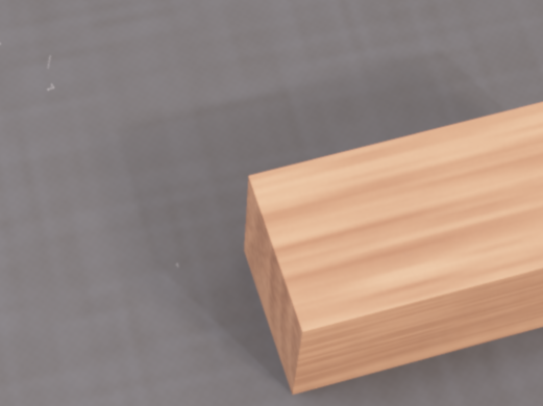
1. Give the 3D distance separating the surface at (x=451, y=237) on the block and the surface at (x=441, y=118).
Roughly 66 mm in a straight line.
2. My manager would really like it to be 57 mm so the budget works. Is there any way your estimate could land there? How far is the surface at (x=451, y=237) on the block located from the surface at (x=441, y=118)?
Around 66 mm.
